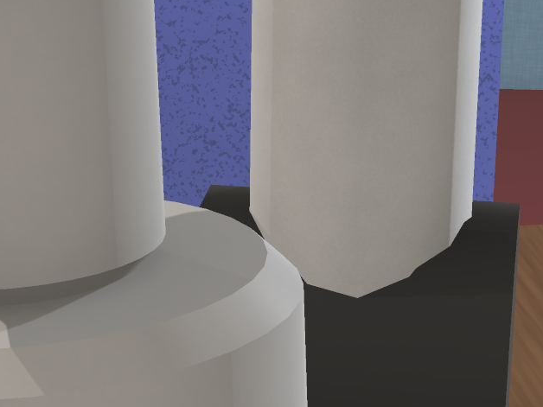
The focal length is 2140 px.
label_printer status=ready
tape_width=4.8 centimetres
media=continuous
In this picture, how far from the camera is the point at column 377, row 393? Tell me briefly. It's 68.7 centimetres away.
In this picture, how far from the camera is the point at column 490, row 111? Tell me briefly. The camera is 165.6 centimetres from the point at column 490, row 111.
